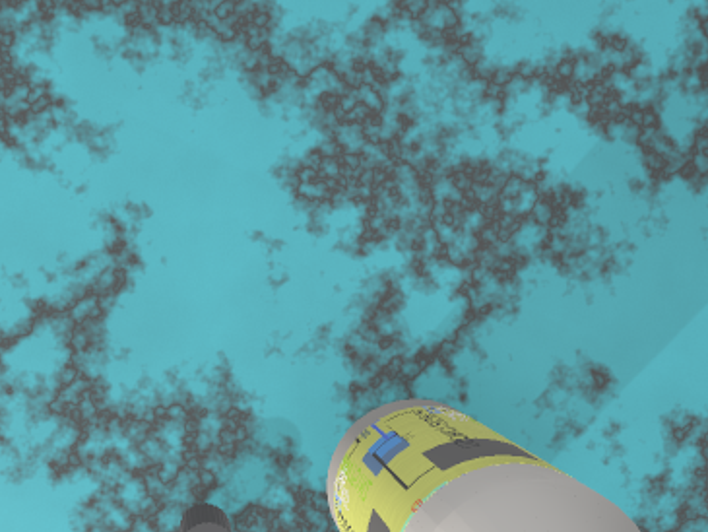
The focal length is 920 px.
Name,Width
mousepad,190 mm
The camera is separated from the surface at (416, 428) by 314 mm.
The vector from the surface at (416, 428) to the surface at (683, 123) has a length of 158 mm.
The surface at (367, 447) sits 323 mm from the camera.
